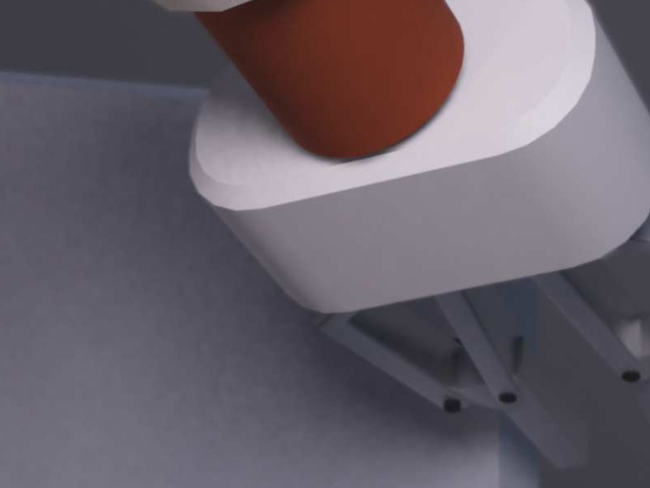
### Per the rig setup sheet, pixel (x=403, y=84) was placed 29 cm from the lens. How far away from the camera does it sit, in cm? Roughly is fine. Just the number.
29

